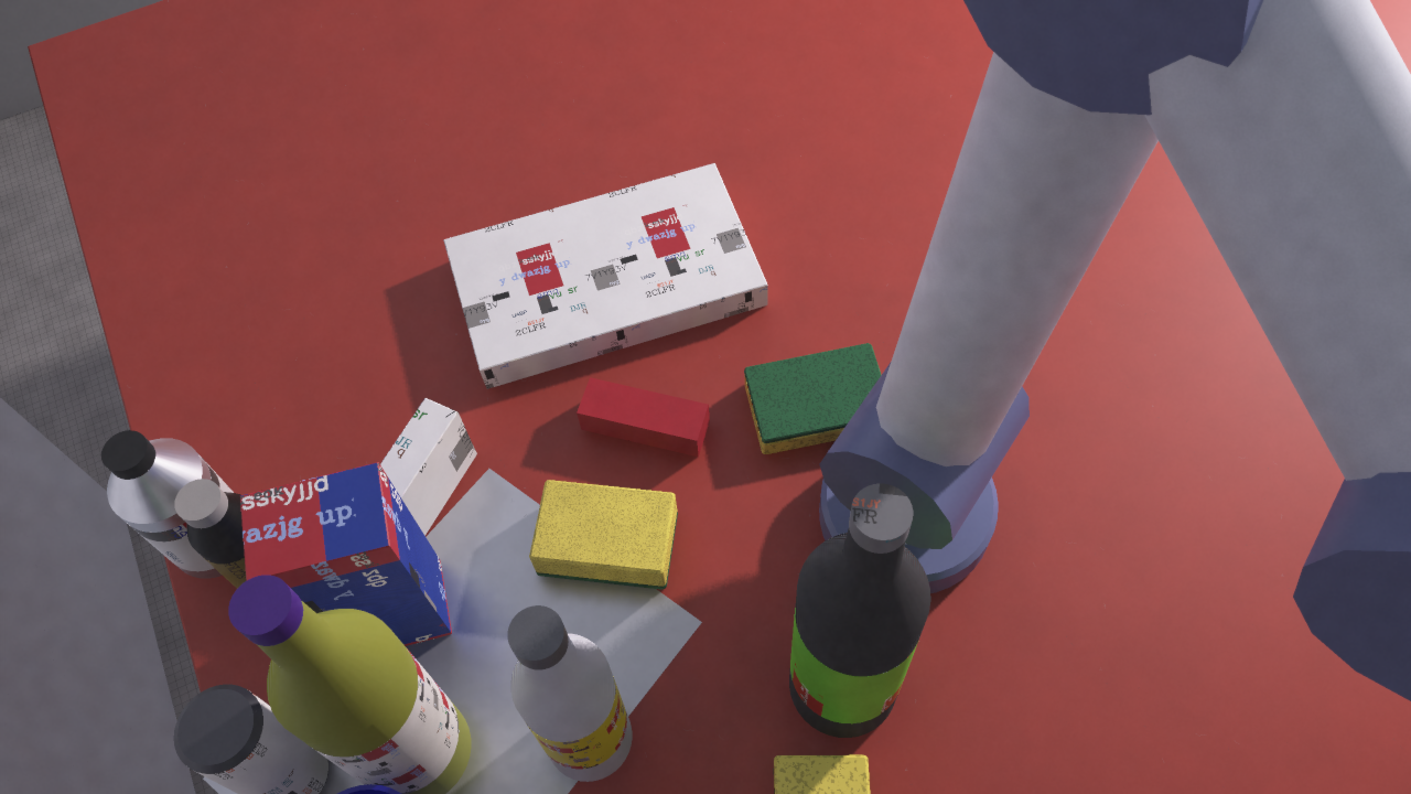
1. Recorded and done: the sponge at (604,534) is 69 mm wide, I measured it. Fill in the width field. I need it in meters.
0.069 metres
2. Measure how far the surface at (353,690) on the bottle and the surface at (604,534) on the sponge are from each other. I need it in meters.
0.262 metres
